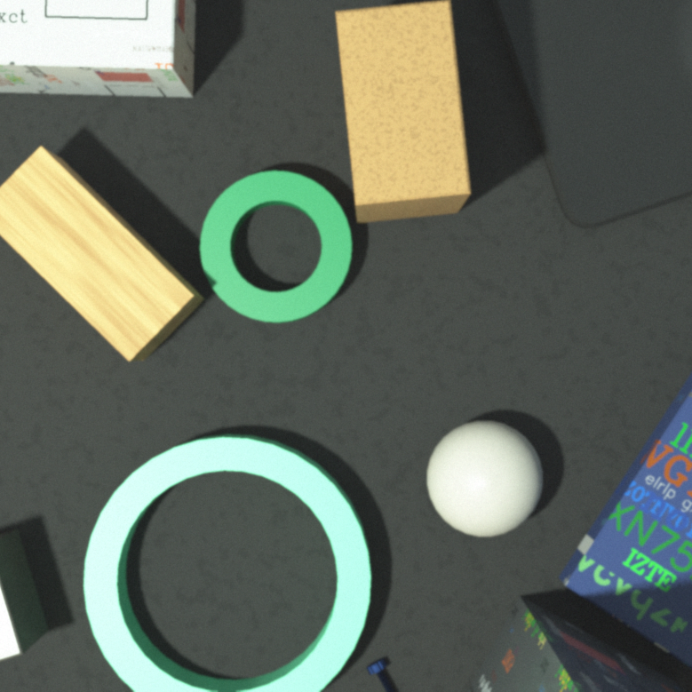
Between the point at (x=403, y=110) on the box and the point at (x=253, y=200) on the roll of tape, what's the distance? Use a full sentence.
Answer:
The point at (x=403, y=110) on the box and the point at (x=253, y=200) on the roll of tape are 88 mm apart.
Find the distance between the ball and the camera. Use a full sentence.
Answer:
The camera depth at the ball is 629 mm.
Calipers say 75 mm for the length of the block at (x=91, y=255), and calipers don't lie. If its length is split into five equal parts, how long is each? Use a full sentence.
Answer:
That comes to 15 mm.
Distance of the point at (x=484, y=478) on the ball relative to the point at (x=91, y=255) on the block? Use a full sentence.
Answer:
In the real scene, the point at (x=91, y=255) on the block and the point at (x=484, y=478) on the ball are separated by 151 mm, point to point.
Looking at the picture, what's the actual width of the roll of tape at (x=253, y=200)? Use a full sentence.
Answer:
The physical width of the roll of tape at (x=253, y=200) comes out to 52 mm.
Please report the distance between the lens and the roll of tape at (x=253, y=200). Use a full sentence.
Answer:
The camera depth at the roll of tape at (x=253, y=200) is 650 mm.
